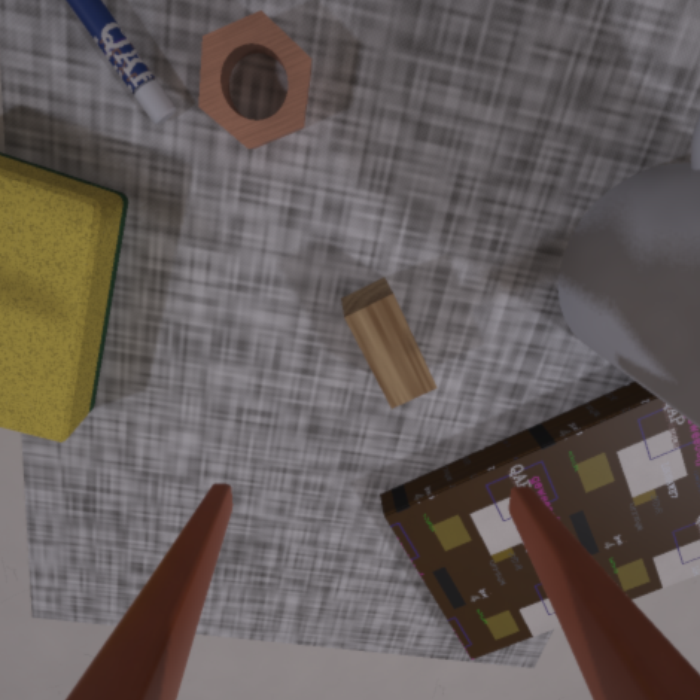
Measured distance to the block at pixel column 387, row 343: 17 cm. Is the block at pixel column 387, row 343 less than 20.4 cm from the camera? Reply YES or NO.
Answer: YES
